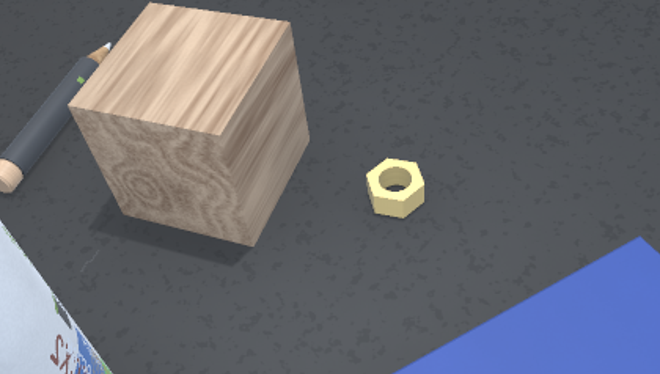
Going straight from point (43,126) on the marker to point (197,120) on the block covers 11.3 centimeters.
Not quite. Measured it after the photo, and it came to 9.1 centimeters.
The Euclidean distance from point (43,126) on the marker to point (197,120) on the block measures 9.1 centimeters.
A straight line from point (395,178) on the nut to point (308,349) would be 6.3 centimeters long.
